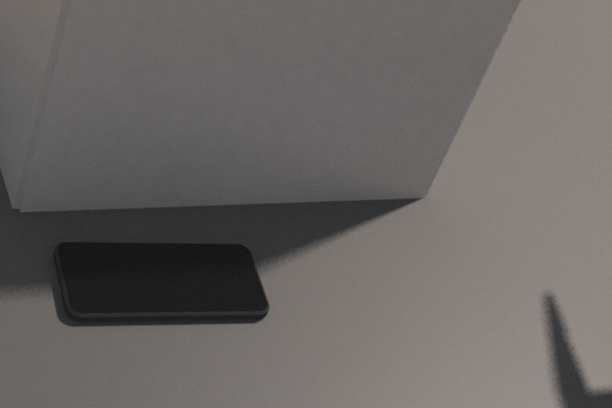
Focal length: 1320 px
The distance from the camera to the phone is 916 millimetres.
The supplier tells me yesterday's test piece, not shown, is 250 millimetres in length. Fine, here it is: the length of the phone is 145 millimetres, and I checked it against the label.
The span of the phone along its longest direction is 145 millimetres.
